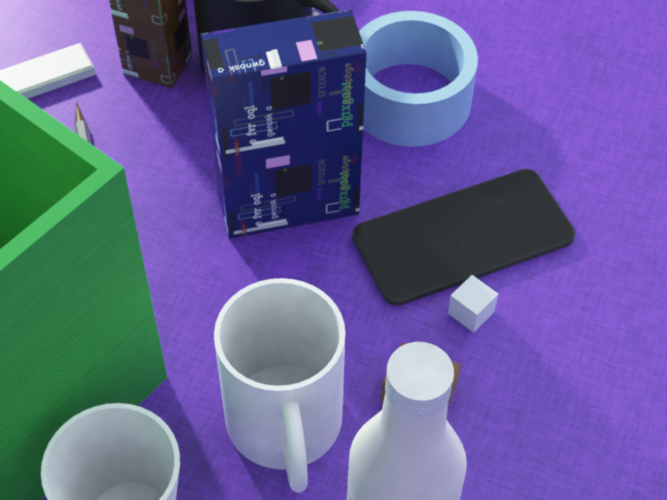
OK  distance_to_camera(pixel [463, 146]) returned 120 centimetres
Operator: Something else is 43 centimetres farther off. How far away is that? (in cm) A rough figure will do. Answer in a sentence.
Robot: It works out to 163 centimetres.
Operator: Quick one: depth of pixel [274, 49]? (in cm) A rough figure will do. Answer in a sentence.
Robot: That's 97 centimetres.
